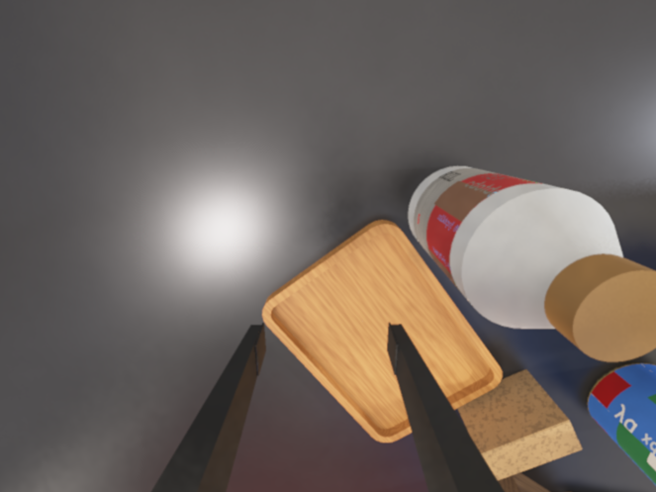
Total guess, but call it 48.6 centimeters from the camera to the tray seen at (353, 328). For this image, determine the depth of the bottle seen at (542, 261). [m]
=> about 0.108 m
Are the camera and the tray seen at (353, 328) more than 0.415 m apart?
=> no
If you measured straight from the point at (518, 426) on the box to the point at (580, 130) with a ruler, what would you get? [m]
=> about 0.204 m
